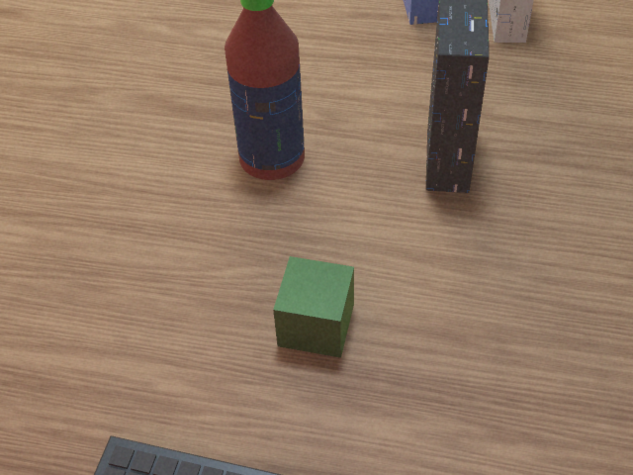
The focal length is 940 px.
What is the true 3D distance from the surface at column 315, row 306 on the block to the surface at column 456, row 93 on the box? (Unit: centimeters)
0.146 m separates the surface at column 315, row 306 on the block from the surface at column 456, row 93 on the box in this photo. 14.6
